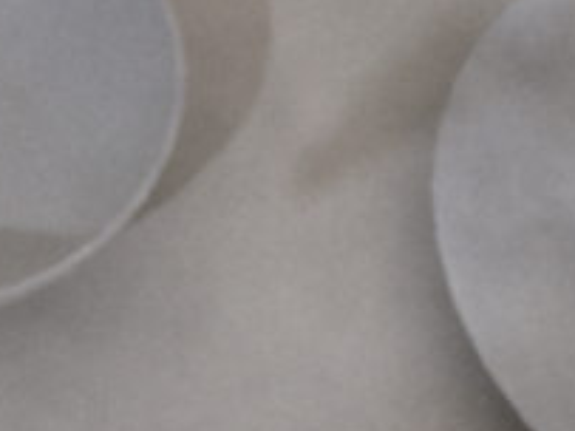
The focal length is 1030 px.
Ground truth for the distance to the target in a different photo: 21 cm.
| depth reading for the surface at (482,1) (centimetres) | 44 |
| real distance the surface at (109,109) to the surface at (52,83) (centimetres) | 3 |
